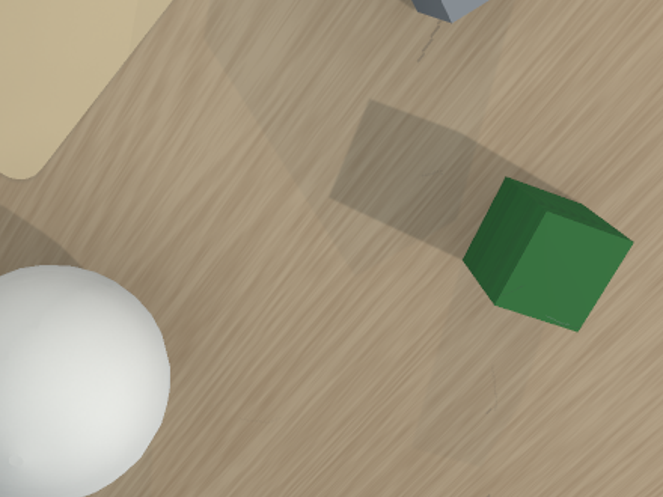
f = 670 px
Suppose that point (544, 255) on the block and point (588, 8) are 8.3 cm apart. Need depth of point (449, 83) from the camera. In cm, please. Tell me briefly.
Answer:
23.4 centimetres from the camera.
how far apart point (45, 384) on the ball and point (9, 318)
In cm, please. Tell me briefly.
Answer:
Straight line: 2.3 centimetres.
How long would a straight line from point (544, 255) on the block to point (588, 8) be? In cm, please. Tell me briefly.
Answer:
It comes to 8.3 centimetres.
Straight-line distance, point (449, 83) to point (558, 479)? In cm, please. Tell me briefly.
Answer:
Straight line: 19 centimetres.
